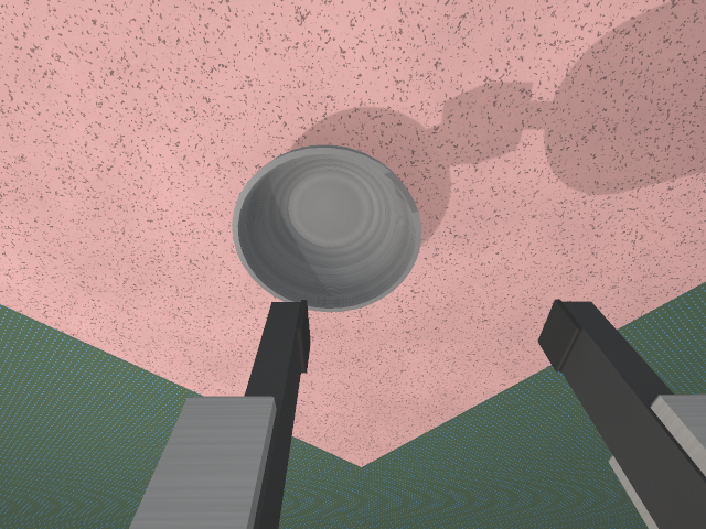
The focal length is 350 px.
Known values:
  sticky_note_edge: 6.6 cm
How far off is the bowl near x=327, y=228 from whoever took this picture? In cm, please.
22.1 cm
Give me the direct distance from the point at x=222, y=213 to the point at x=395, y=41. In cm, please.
13.7 cm
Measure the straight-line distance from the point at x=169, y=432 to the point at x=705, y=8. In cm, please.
253.5 cm
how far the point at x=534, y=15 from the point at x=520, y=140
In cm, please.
5.7 cm
